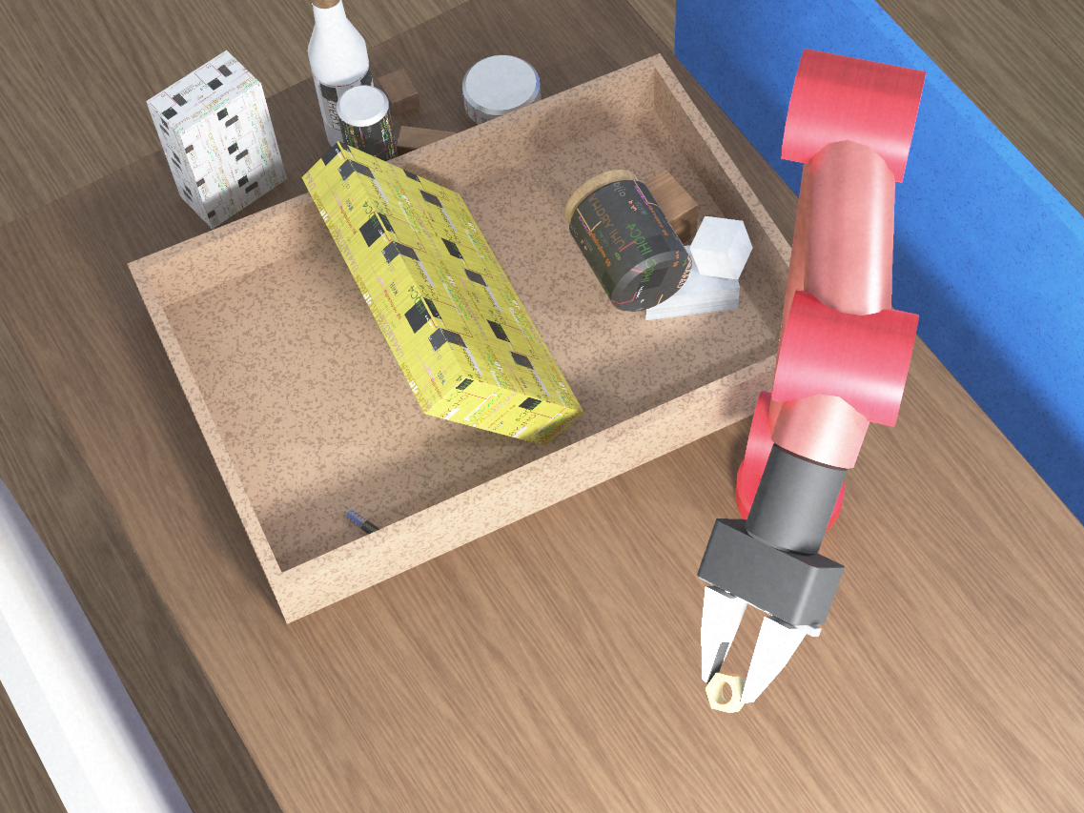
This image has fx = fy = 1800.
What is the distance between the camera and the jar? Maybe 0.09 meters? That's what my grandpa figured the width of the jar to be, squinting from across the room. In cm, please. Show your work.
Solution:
True span ≈ 8.7 cm
Edges: (588, 262), (664, 217)
Apparent span = √((664 - 588)² + (262 - 217)²) = 88 px
Depth = focal length · true span / apparent span = 1800 · 8.7 / 88 = 178.0 cm
